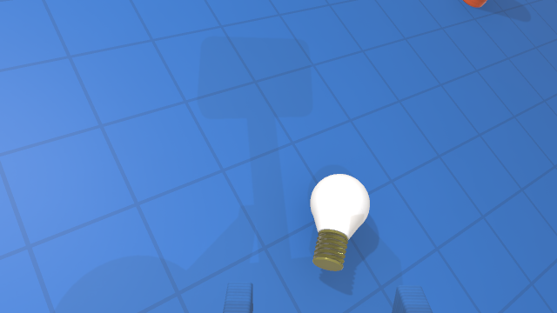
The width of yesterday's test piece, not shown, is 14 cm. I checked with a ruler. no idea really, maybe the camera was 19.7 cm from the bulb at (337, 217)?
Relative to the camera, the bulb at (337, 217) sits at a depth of 21.2 cm.
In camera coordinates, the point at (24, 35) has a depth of 23.6 cm.
